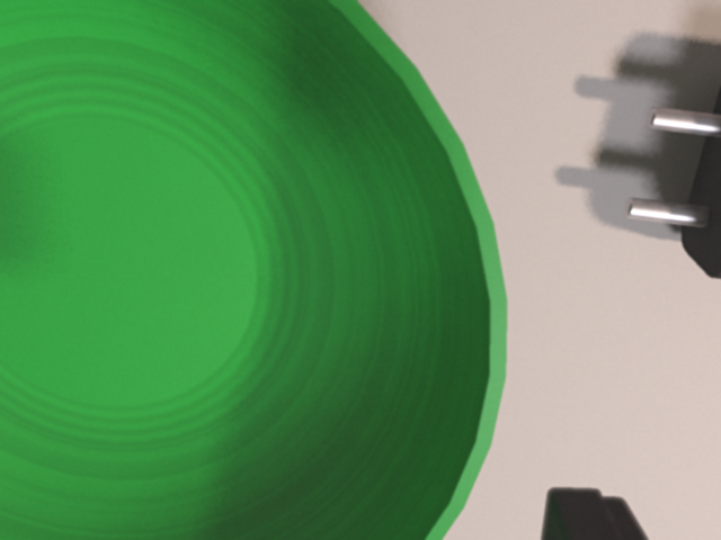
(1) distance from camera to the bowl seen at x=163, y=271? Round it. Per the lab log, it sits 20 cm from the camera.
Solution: 20 cm
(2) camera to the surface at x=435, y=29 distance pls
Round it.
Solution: 18 cm
